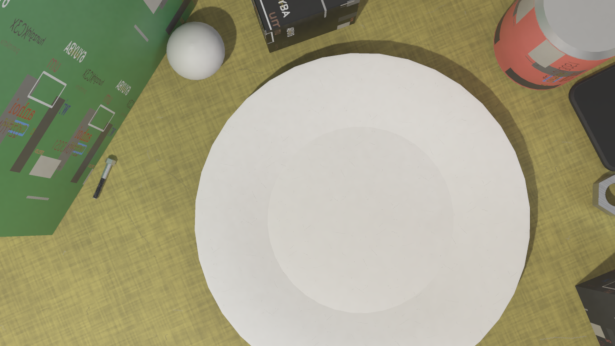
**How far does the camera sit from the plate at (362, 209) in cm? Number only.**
61.8

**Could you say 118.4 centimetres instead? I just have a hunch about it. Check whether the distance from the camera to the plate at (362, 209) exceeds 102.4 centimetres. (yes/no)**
no

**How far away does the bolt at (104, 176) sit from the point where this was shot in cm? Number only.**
61.8

